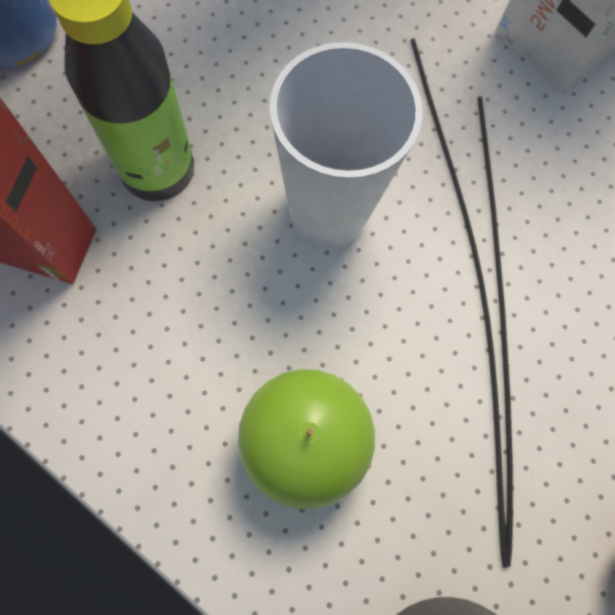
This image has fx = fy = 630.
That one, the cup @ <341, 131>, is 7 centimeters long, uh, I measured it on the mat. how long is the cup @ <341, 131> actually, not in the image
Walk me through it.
True span = 7.0 cm (given)
There's nothing to calculate: the length is 7.0 cm.
